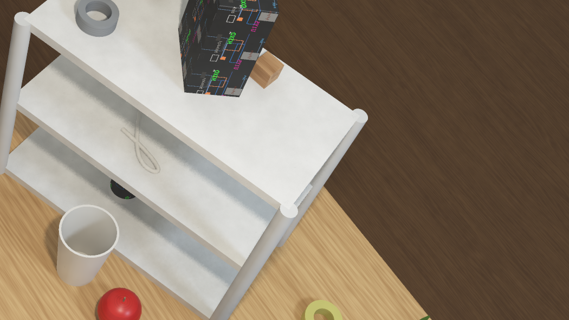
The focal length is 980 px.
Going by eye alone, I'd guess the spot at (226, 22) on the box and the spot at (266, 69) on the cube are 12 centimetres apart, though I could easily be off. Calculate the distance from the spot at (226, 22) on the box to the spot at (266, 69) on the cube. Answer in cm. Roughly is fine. 14 centimetres
